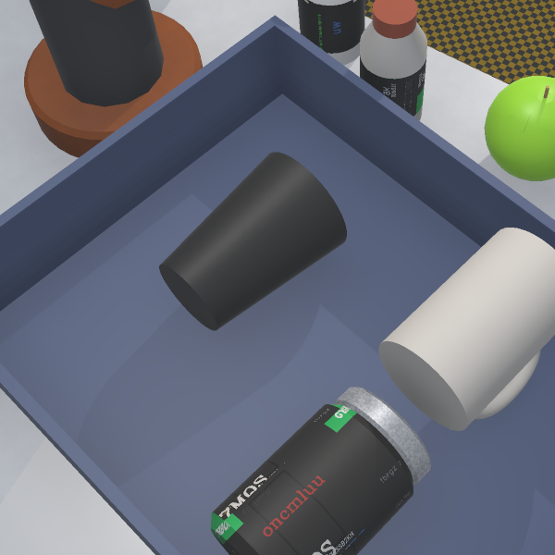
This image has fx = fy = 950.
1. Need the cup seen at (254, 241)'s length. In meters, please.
0.117
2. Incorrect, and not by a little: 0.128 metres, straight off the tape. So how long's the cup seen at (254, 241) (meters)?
0.128
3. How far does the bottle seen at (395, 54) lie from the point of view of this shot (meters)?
0.705
